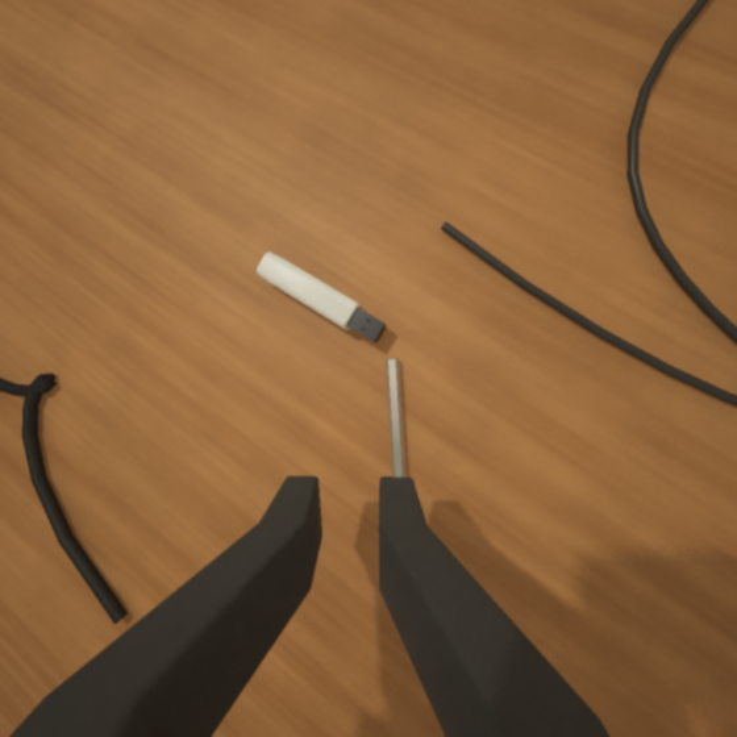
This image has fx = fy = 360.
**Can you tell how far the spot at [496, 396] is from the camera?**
128 millimeters.

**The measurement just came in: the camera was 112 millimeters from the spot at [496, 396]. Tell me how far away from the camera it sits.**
112 millimeters.

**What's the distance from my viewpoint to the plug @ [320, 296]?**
115 millimeters.

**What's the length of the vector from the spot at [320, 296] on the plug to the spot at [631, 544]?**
118 millimeters.

